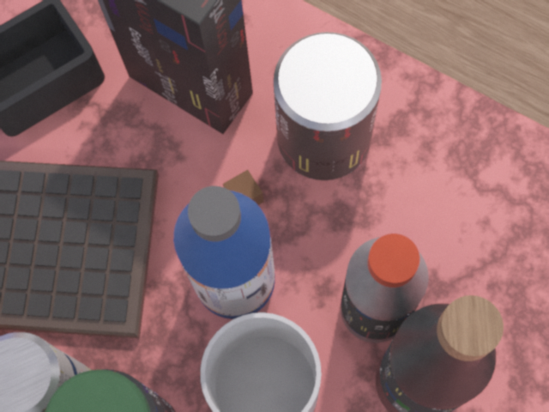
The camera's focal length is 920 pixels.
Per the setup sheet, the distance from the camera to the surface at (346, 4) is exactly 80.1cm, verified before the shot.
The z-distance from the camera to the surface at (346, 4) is 80.1cm.
